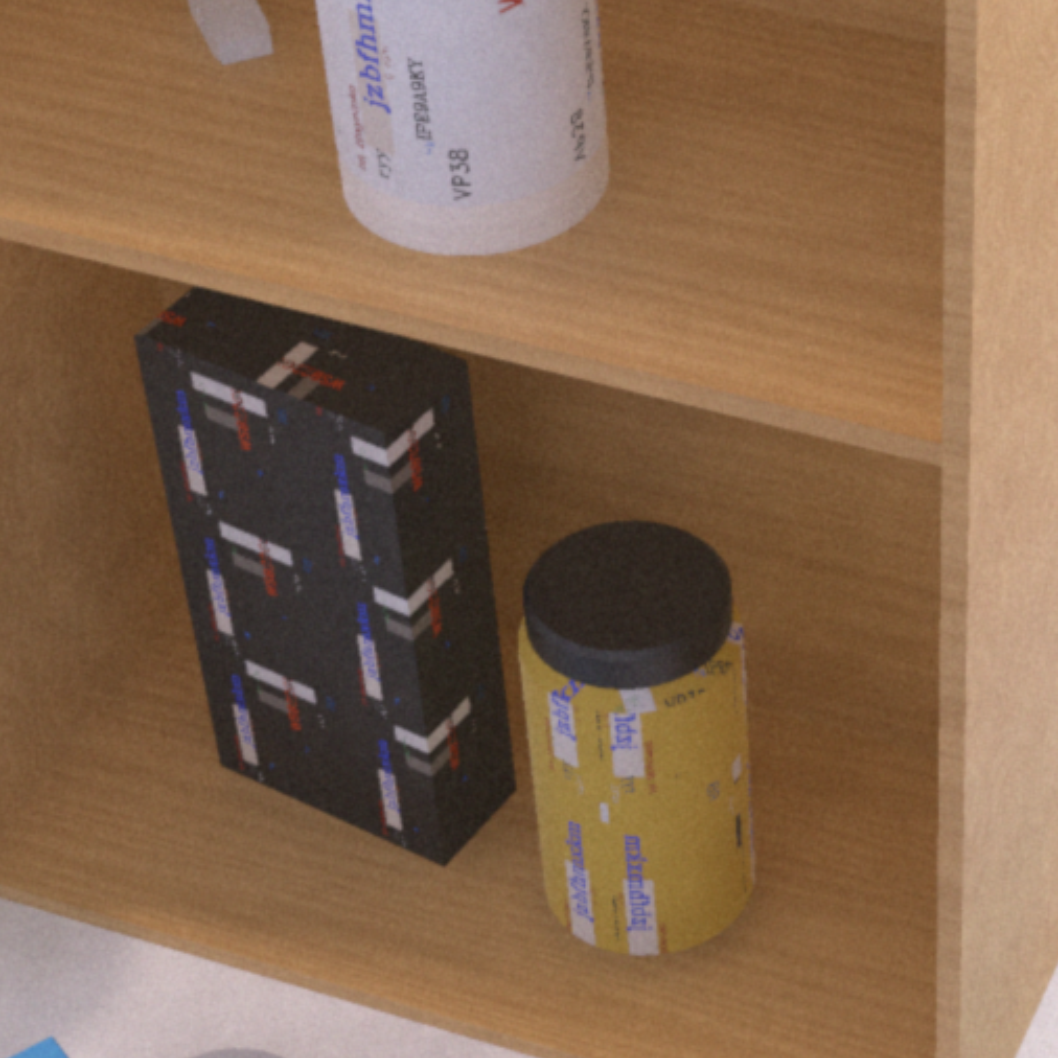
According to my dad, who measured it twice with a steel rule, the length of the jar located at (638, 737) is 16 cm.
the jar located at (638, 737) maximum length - 16 cm
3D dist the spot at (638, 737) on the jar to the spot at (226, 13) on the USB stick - 27 cm
